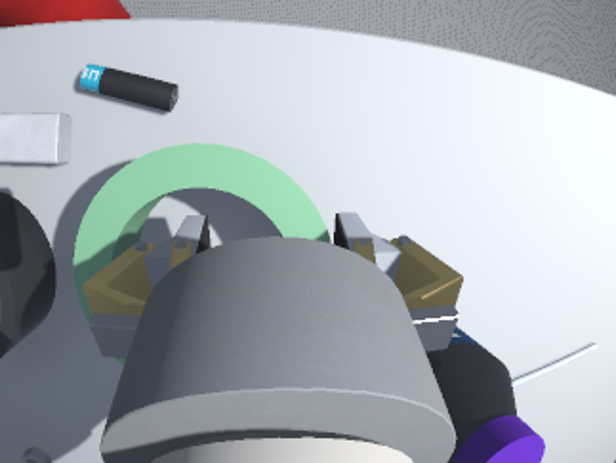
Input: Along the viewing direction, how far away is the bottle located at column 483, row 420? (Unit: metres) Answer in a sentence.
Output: The camera sees the bottle located at column 483, row 420 at a depth of 0.114 m.
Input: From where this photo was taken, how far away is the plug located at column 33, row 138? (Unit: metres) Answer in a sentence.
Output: The plug located at column 33, row 138 has a depth from the camera of 0.155 m.
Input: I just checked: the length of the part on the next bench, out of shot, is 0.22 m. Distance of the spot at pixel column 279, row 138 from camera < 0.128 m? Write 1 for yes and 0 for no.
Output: 0
